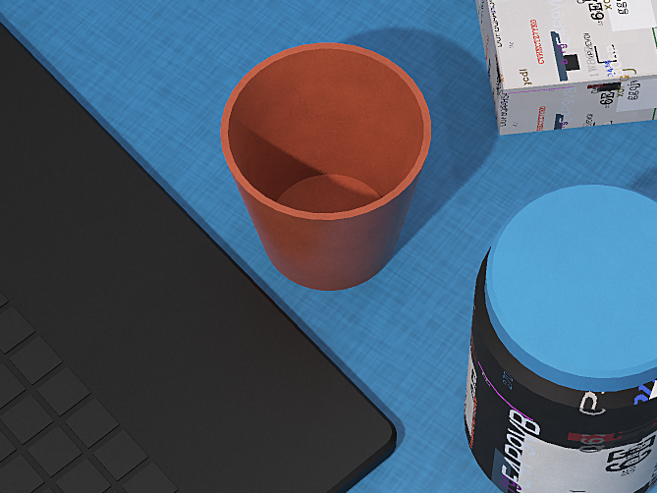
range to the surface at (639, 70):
86.9 centimeters
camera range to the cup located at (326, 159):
87.9 centimeters
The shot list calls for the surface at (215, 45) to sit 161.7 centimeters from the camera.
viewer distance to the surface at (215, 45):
92.7 centimeters
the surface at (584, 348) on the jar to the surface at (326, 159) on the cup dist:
21 centimeters
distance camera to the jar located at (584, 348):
70.4 centimeters
